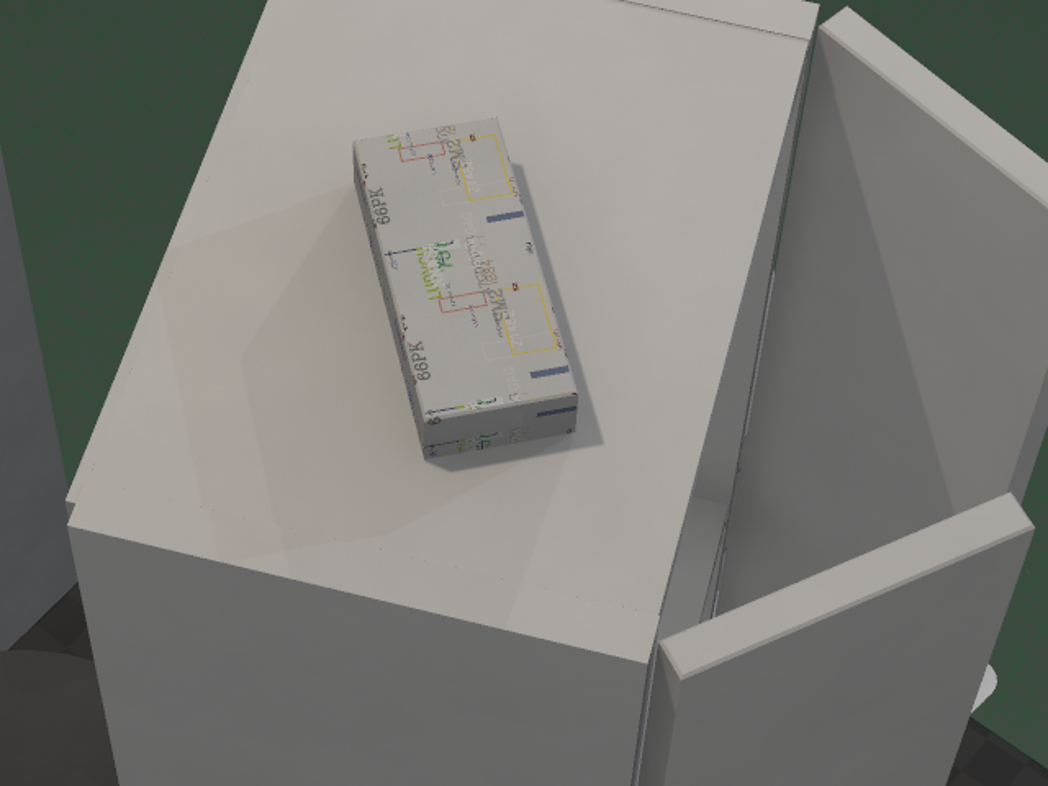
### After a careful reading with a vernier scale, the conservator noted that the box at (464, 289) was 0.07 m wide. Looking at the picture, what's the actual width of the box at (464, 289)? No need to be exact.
0.07 m.

